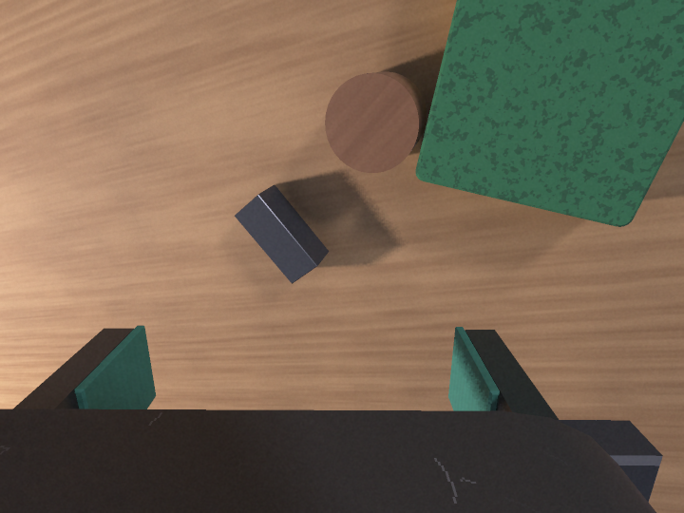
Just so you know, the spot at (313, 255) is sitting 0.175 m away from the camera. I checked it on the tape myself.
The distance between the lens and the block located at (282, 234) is 0.171 m.
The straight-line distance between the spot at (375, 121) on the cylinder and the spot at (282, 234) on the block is 0.061 m.
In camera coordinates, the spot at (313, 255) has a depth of 0.175 m.
